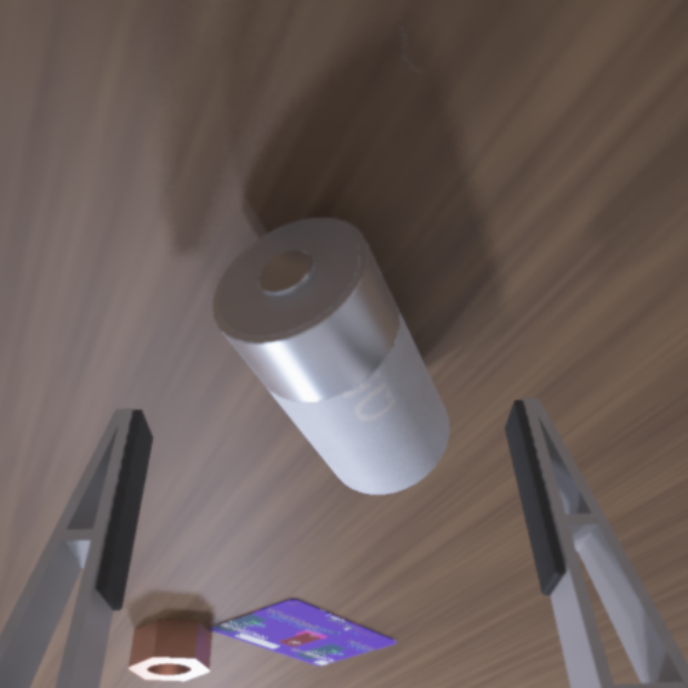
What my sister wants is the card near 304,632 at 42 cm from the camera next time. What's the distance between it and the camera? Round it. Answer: 32 cm.
